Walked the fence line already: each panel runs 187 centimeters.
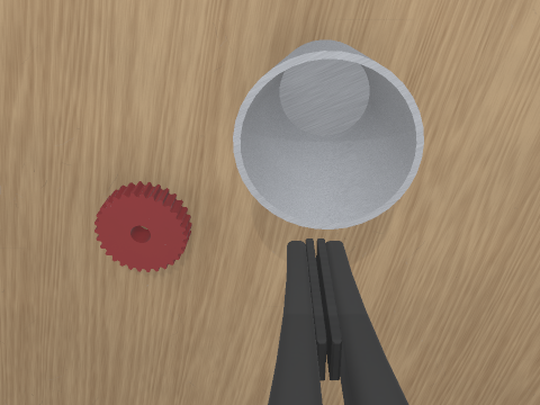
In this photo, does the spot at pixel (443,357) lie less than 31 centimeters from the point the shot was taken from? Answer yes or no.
no
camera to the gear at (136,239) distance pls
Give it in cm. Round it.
32
